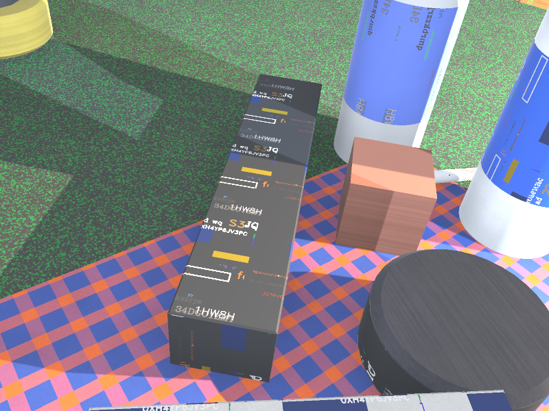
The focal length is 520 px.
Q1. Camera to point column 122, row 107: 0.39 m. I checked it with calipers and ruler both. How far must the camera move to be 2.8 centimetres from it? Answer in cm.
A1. 36.2 centimetres

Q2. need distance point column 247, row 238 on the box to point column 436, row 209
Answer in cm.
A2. ~14.8 centimetres

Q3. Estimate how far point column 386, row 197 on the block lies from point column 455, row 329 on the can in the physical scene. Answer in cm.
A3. ~8 centimetres

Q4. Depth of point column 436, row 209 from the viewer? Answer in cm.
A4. ~33.3 centimetres

